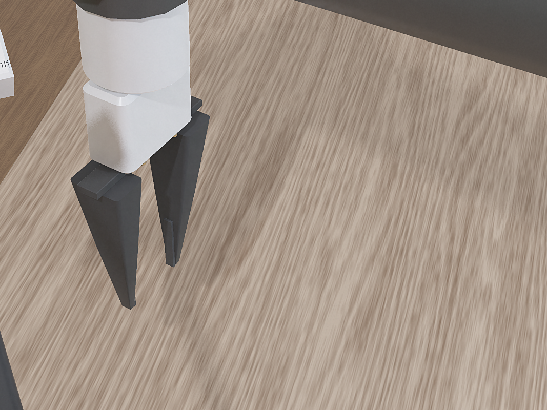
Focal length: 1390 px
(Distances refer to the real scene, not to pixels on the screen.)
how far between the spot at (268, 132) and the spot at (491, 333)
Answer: Roughly 32.7 cm
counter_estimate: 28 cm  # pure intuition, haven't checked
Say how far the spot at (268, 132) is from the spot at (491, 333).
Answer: Roughly 32.7 cm
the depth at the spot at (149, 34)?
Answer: Roughly 80.2 cm
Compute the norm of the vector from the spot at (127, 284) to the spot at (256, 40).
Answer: Roughly 54.6 cm
